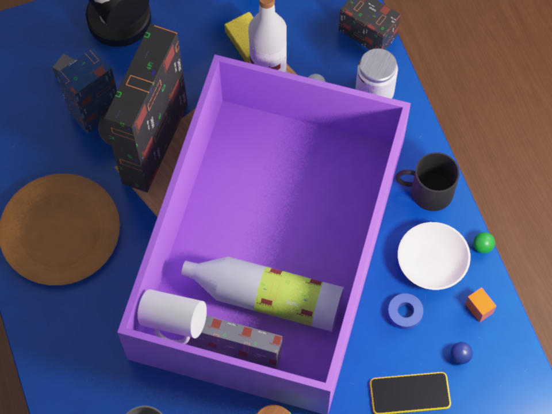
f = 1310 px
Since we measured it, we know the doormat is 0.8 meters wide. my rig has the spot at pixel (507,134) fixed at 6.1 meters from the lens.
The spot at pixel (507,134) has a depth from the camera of 6.1 meters.
